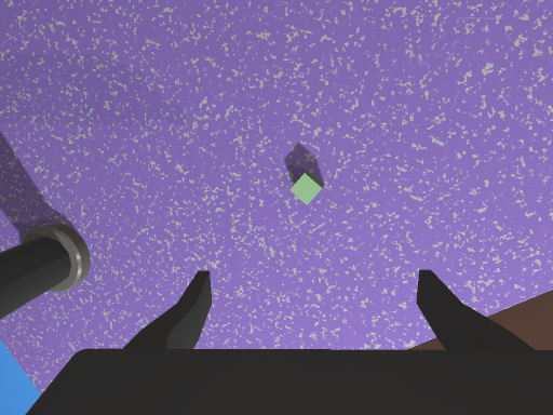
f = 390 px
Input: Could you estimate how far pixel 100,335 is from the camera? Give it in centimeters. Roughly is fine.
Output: about 53 cm
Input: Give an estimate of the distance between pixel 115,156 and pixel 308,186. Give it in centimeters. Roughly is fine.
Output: about 24 cm
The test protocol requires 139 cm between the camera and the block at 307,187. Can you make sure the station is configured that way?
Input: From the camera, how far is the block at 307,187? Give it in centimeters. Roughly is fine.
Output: about 41 cm
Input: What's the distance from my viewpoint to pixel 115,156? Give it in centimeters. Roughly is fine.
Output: about 47 cm
